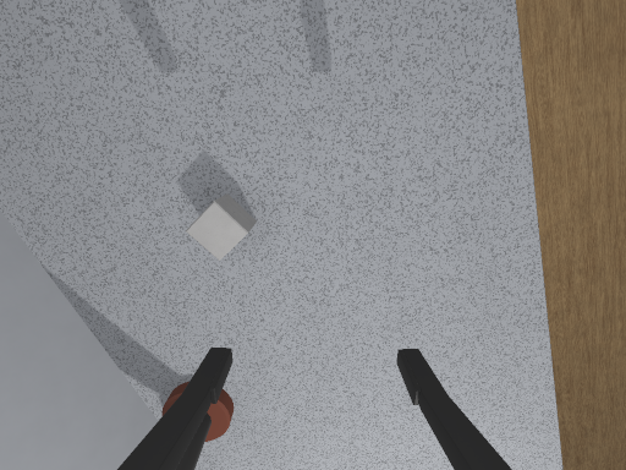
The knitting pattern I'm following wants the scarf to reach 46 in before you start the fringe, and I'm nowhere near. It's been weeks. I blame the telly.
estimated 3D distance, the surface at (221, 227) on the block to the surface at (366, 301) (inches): 7.3
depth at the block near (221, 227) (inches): 9.5
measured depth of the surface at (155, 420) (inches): 27.2
